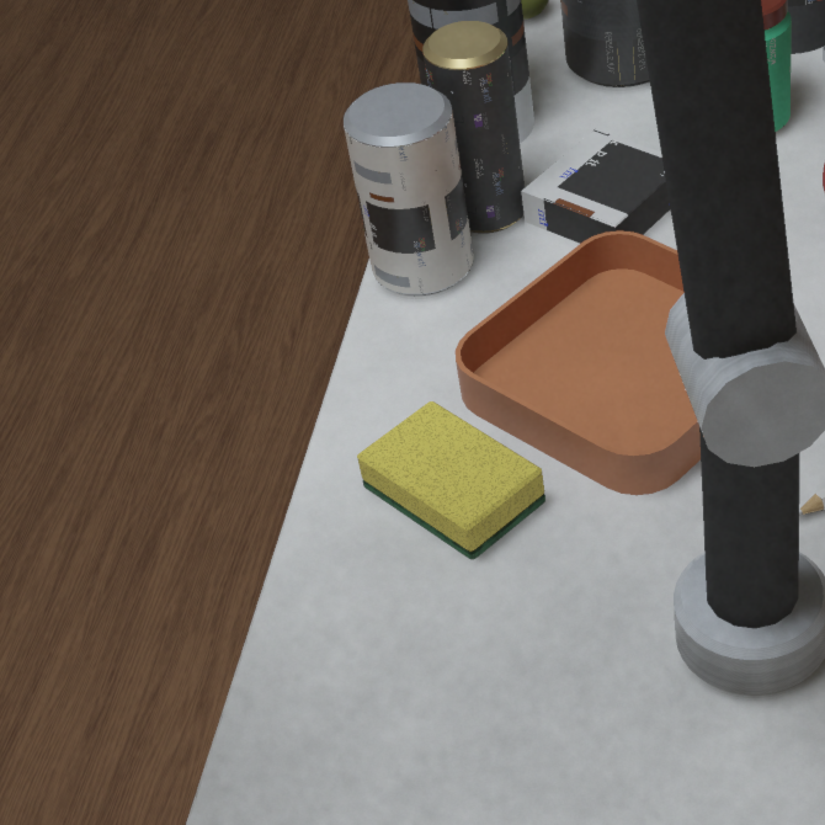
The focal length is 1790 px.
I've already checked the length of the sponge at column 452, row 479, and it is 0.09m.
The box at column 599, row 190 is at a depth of 1.13m.
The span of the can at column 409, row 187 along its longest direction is 0.13m.
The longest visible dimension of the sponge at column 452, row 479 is 0.09m.
